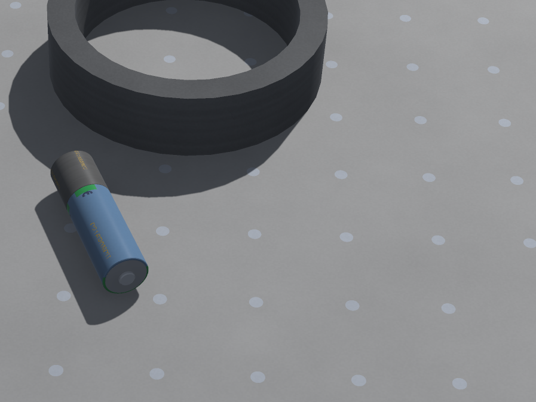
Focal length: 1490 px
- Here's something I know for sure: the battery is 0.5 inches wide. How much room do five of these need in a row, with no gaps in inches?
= 2.5
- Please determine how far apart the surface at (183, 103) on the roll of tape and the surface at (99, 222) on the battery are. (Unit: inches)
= 1.9
